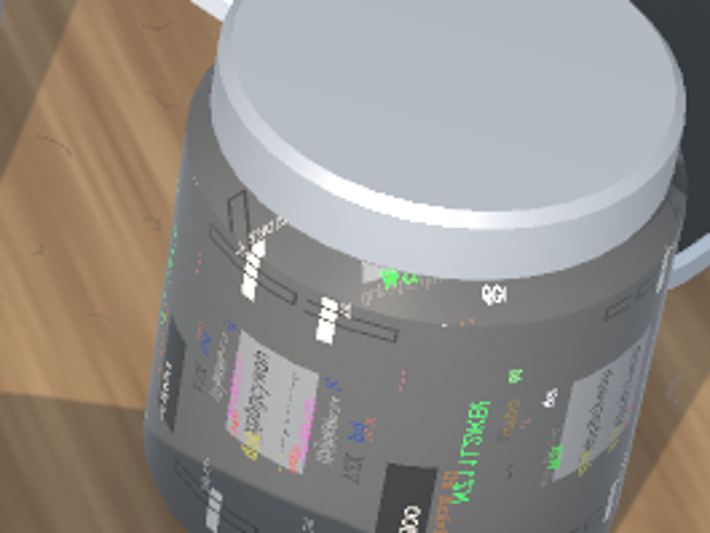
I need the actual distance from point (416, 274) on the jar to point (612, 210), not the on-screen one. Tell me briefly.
Straight line: 3.4 cm.
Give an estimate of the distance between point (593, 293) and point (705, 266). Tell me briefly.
Just about 12.7 cm.
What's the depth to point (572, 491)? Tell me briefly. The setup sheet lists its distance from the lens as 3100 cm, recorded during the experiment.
Roughly 87.9 cm. The 3100 cm figure must have the wrong number or unit.
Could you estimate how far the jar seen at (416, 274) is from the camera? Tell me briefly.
The depth is 83.7 cm.
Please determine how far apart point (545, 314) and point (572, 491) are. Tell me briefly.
It's about 4.8 cm.
